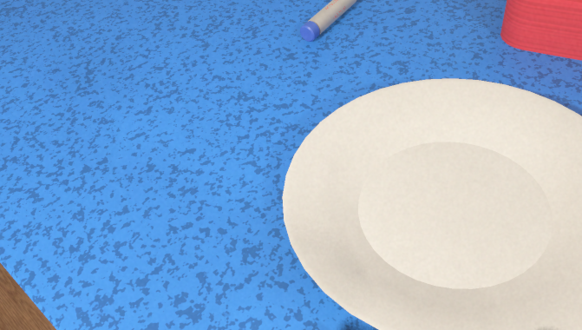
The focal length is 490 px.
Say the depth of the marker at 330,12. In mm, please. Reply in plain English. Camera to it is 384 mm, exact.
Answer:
The scene depth at the marker at 330,12 is 384 mm.
